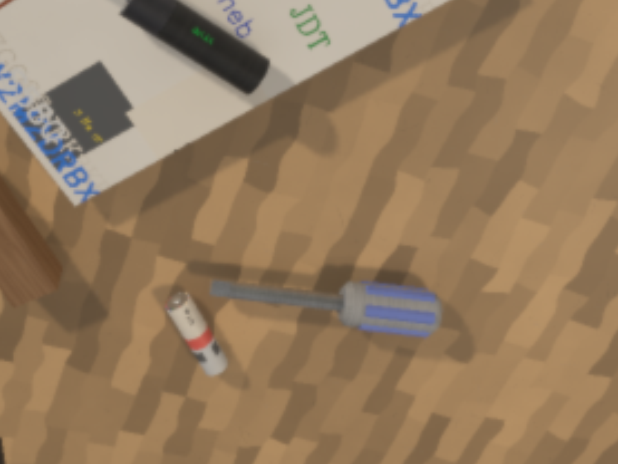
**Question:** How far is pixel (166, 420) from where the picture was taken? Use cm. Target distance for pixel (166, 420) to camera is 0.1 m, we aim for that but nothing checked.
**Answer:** 51 centimeters

